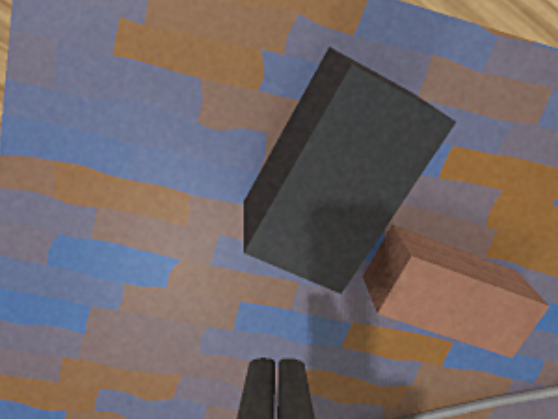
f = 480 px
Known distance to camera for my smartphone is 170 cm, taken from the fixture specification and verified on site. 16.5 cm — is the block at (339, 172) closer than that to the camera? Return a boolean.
false

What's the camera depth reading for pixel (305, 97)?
23.1 cm

